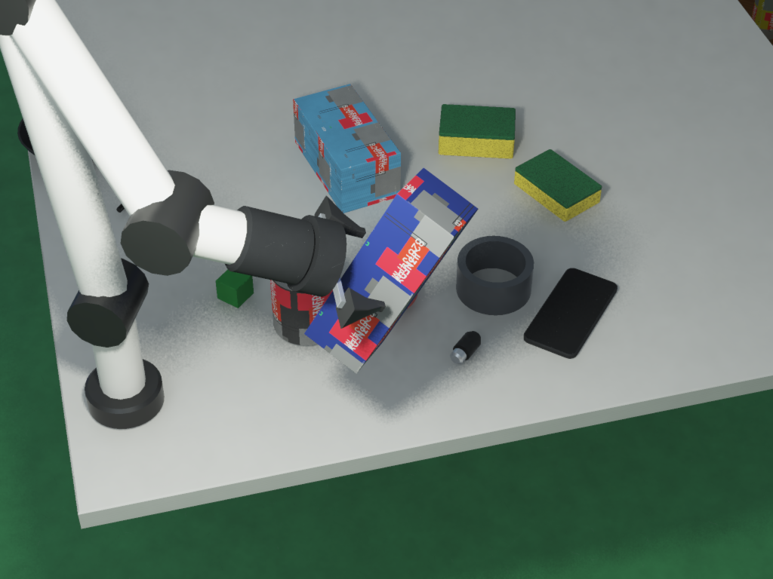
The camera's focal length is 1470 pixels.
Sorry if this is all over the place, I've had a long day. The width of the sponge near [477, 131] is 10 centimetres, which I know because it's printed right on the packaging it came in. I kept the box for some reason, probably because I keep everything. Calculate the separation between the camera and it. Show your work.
True span: about 10.0 cm (as stated)
Edge pixels: (440, 129), (514, 133)
Apparent span = sqrt((514 - 440)^2 + (133 - 129)^2) = 74 px
Distance from the camera = focal length * true span / apparent span = 1470 * 10.0 / 74 = 198.6 cm
